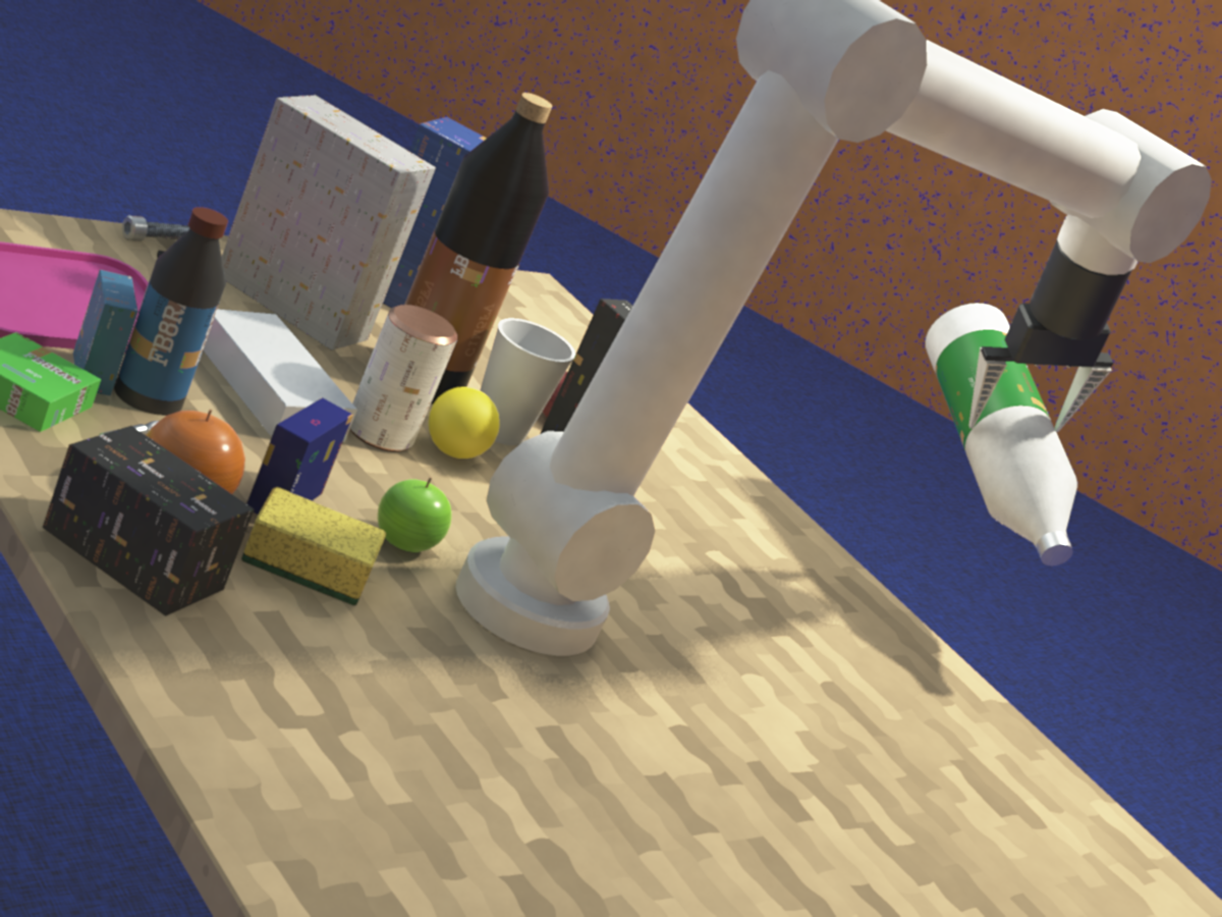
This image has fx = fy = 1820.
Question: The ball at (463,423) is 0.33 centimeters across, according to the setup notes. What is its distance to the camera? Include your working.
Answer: 0.33 centimeters can't be right, so I'll go by the picture.
Physical size: about 6.6 cm
Endpoints: (428, 422), (499, 422)
Size in the image = 499 - 428 = 71 px
Depth = focal length * physical size / size in the image = 1820 * 6.6 / 71 = 169.2 cm
